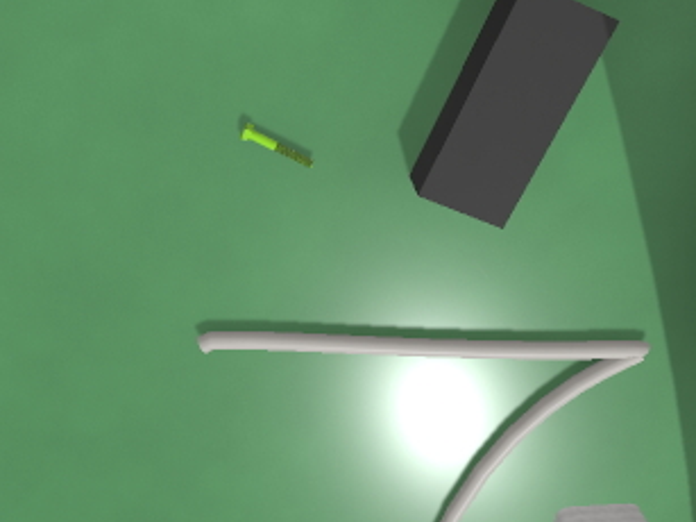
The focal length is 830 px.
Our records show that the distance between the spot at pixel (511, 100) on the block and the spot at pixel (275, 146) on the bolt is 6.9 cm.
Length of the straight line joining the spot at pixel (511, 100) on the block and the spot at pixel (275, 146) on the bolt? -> 6.9 cm
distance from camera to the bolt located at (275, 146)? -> 25.1 cm
